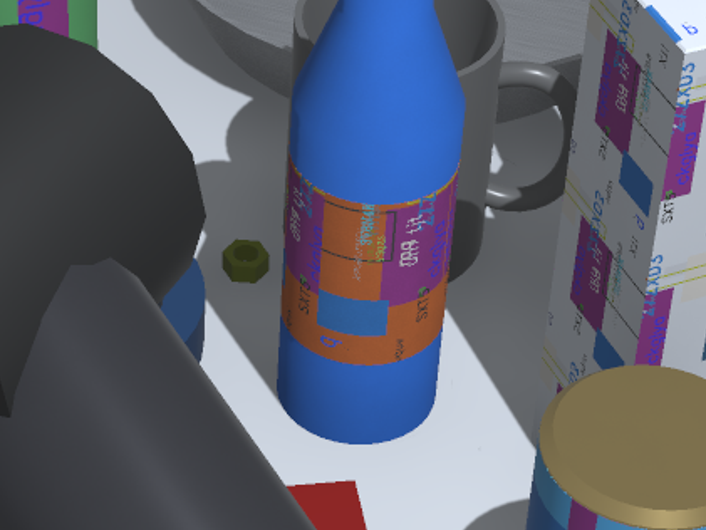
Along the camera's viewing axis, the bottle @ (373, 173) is 97 cm out.
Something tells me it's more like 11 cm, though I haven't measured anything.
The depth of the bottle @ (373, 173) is 97 cm.
